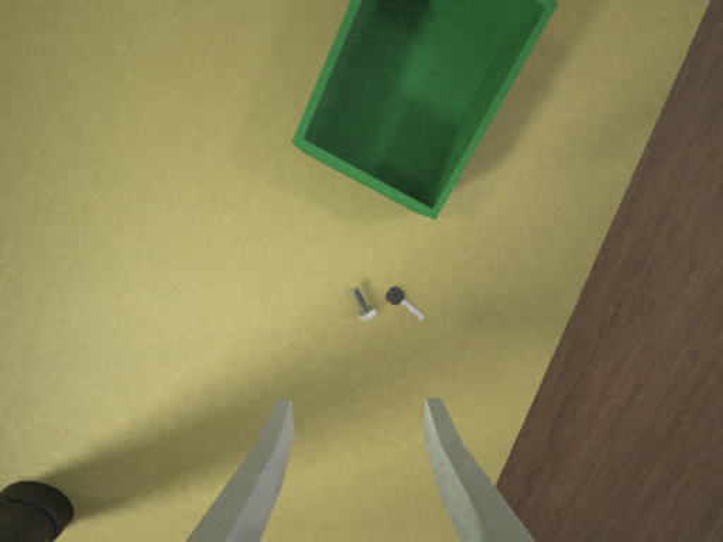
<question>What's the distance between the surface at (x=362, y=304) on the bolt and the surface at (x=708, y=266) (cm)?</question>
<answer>Approximately 148.2cm</answer>
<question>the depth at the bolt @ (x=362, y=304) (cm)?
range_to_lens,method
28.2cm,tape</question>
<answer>28.2cm</answer>
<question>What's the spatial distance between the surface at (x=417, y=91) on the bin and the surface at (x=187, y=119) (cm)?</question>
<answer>Approximately 19.4cm</answer>
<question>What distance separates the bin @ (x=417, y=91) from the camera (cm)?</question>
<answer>Approximately 24.2cm</answer>
